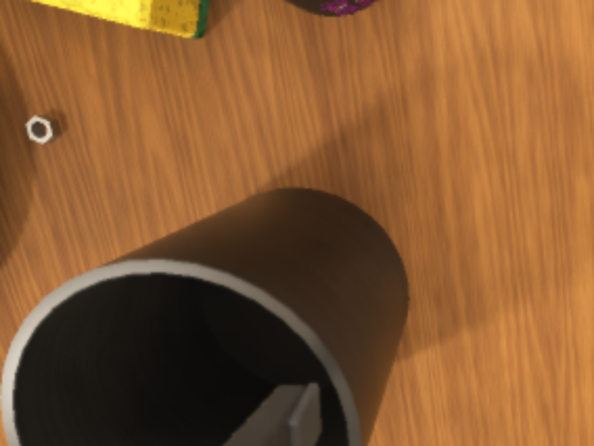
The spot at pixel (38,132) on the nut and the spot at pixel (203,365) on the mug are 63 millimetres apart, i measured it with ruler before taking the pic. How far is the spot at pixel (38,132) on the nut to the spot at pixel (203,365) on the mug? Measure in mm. 63
